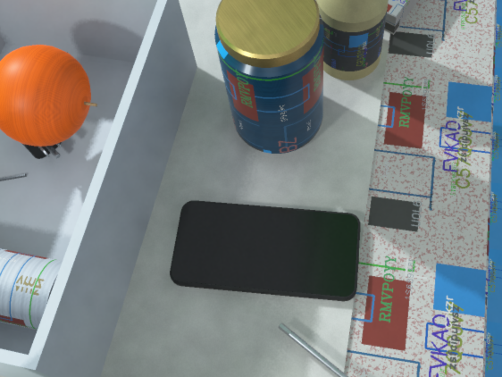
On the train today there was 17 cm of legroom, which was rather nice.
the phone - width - 7 cm.
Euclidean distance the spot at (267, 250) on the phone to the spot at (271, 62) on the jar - 16 cm.
